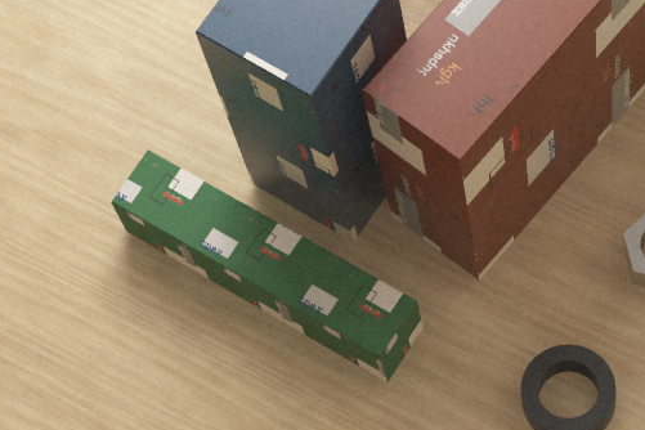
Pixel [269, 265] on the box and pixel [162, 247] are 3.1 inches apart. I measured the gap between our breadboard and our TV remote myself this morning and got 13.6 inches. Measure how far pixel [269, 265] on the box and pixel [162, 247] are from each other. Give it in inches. 3.1 inches
